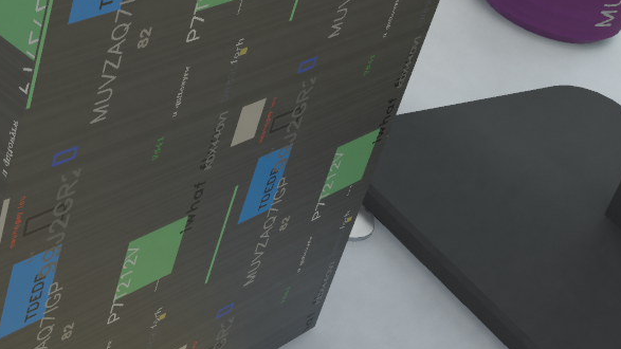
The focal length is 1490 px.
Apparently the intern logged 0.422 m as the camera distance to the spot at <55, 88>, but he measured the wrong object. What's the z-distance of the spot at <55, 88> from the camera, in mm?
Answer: Approximately 304 mm.
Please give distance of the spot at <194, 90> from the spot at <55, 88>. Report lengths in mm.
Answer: It comes to 49 mm.
